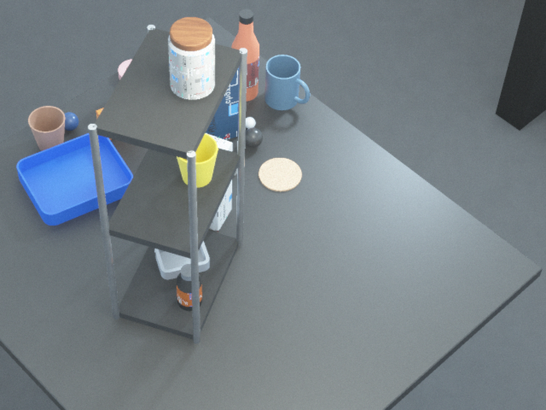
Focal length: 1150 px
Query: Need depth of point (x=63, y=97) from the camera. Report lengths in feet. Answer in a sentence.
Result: That's 12 ft.
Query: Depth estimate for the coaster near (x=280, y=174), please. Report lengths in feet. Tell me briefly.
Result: 8 ft, roughly.
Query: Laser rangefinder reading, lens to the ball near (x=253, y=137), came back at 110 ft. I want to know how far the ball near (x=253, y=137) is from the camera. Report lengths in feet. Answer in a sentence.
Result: It looks closer to 8.1 ft, so I'd double-check that 110 ft.
